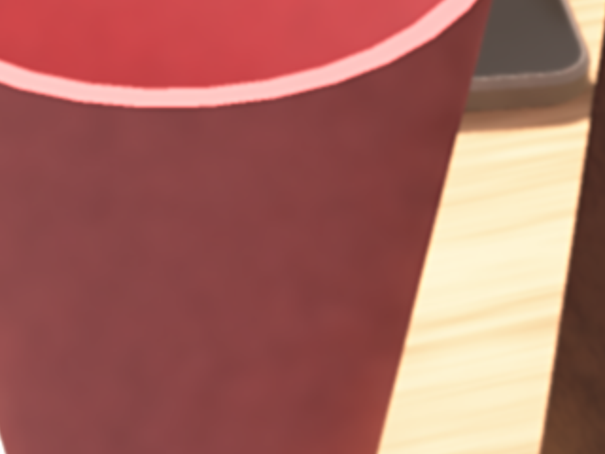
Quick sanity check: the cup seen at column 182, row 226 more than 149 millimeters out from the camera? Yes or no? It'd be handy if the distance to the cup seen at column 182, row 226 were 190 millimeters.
Yes.
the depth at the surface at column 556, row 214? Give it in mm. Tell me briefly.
The camera is 359 millimeters from the surface at column 556, row 214.
